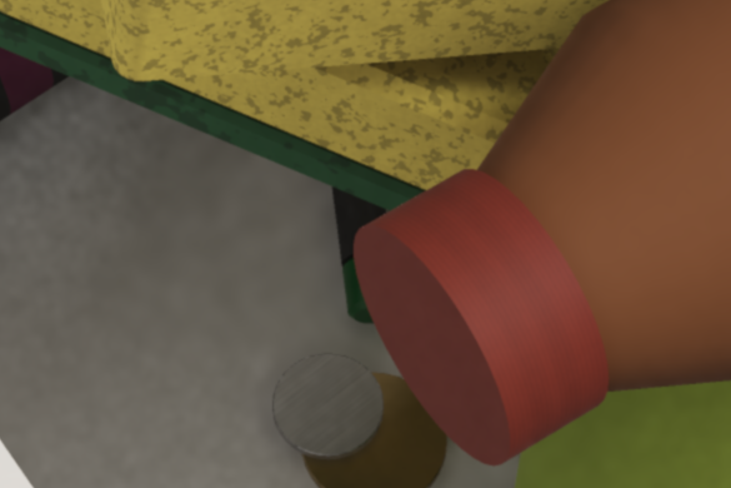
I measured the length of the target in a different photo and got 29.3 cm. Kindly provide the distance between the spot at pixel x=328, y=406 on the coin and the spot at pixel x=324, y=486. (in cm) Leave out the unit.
1.4
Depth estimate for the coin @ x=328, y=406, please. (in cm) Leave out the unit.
52.4
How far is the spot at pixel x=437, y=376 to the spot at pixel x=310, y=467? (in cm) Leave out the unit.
18
